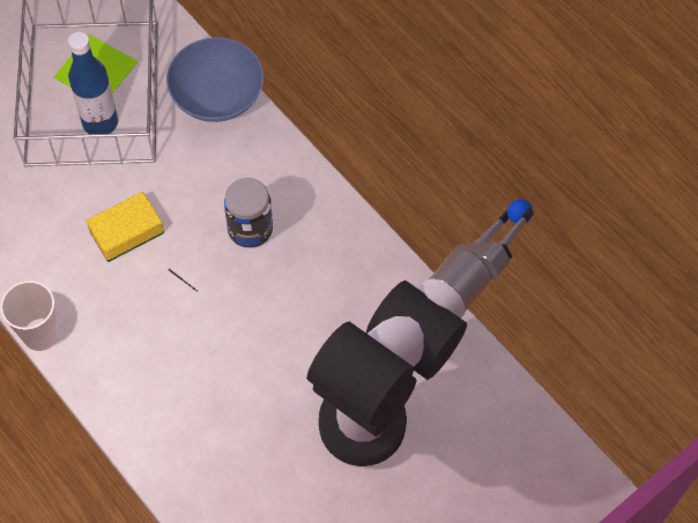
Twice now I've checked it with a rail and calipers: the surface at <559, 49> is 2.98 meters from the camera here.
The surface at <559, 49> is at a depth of 2.98 meters.
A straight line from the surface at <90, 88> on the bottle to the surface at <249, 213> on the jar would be 0.27 meters long.
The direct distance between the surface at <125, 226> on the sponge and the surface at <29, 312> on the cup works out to 0.17 meters.
